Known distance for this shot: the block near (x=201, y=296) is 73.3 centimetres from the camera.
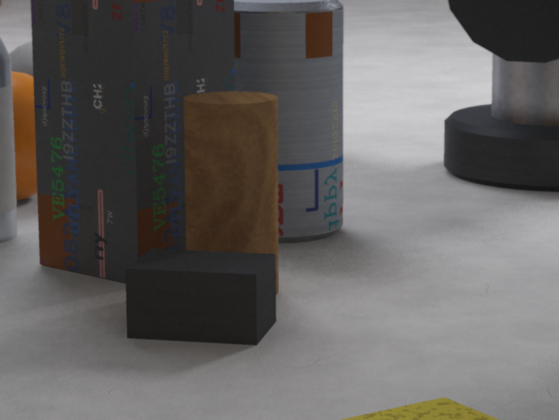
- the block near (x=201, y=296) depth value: 73.3 centimetres
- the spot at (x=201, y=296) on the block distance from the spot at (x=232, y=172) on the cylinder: 7.9 centimetres
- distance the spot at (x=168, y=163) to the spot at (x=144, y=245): 4.2 centimetres
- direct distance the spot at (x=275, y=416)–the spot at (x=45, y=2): 29.6 centimetres
